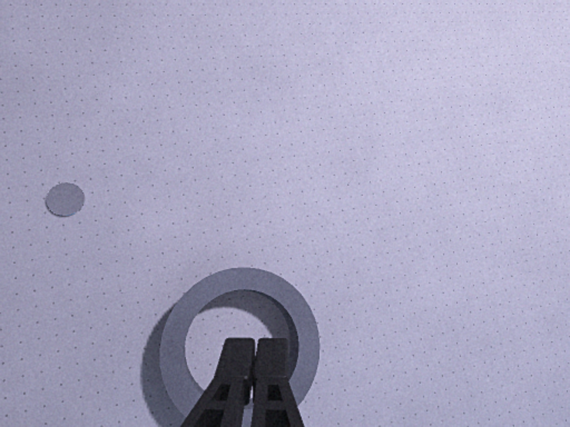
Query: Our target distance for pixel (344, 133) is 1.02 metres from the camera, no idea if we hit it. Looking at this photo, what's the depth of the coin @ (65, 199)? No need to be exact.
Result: 0.27 metres
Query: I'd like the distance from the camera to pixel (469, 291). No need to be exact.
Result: 0.33 metres
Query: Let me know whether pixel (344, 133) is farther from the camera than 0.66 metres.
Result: no
